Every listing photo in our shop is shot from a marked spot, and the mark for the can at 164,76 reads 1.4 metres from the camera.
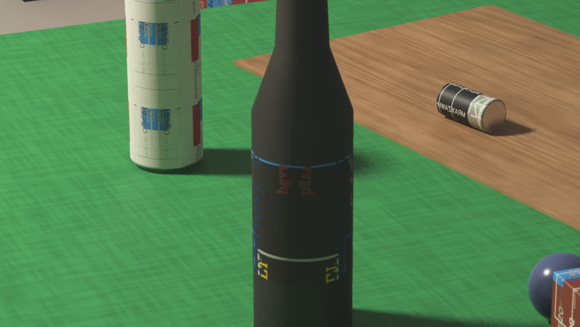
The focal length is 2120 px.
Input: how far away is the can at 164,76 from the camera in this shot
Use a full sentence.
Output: The distance between the lens and the can at 164,76 is 1.4 metres.
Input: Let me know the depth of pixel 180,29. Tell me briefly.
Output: The distance between the lens and pixel 180,29 is 1.39 metres.
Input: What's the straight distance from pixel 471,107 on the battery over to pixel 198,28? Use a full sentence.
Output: The vector from pixel 471,107 on the battery to pixel 198,28 has a length of 0.21 metres.
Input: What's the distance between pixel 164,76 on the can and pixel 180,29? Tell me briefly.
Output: Pixel 164,76 on the can and pixel 180,29 are 0.03 metres apart.
